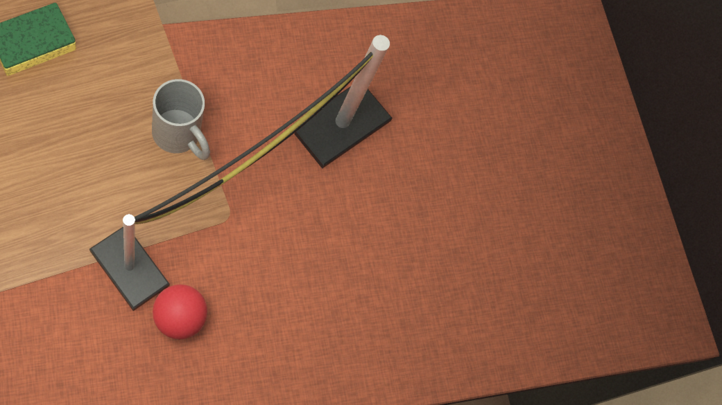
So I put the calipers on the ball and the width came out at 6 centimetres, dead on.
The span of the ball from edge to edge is 6 centimetres.
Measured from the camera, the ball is 108 centimetres away.
